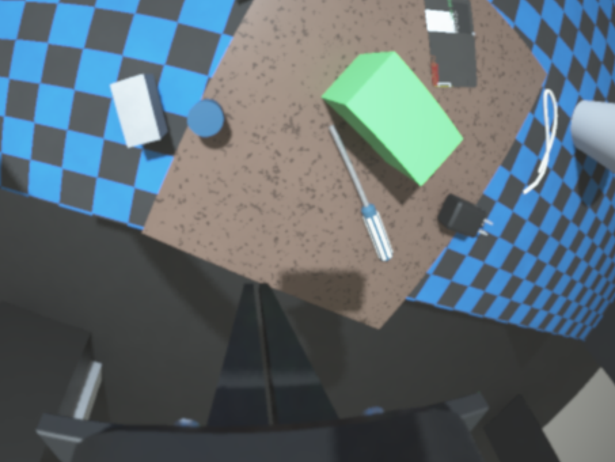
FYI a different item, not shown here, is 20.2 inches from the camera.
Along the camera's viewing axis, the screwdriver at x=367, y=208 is 11.8 inches out.
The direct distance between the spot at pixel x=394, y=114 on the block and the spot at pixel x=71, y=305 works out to 52.6 inches.
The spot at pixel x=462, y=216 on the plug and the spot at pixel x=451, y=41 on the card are 6.4 inches apart.
